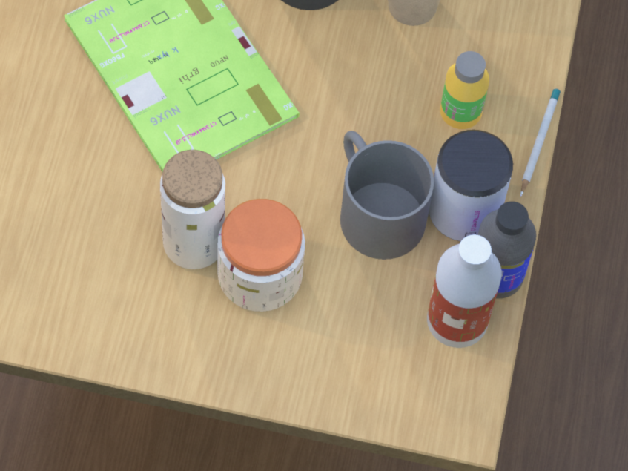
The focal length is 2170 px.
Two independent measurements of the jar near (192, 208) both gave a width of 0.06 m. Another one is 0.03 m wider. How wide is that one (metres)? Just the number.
0.09
